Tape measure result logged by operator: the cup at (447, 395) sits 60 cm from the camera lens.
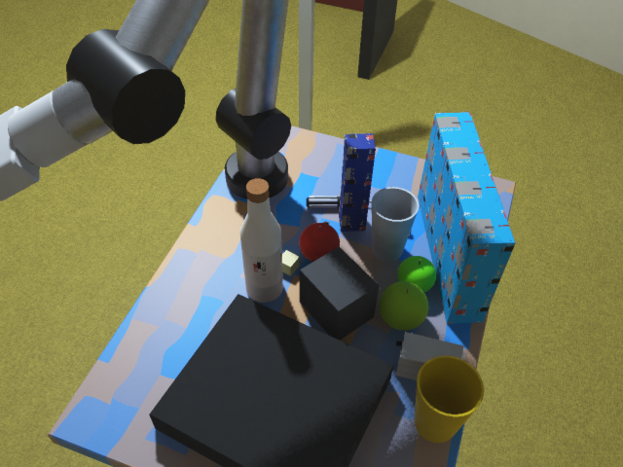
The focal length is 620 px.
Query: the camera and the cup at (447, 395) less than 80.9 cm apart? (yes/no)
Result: yes
